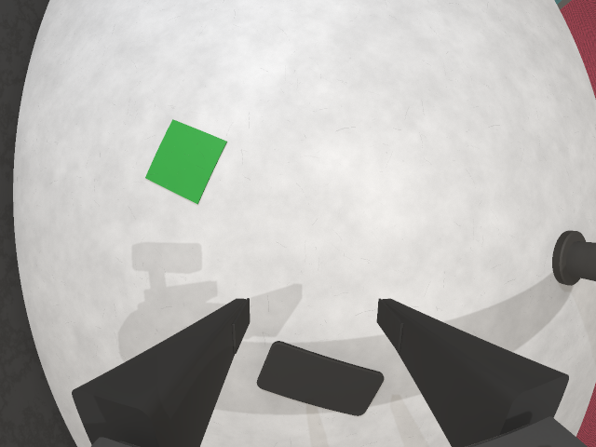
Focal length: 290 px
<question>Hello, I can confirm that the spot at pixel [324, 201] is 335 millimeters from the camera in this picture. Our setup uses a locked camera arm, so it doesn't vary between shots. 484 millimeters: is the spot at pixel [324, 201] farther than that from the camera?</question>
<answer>no</answer>
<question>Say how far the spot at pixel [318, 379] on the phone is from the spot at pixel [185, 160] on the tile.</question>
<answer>321 millimeters</answer>
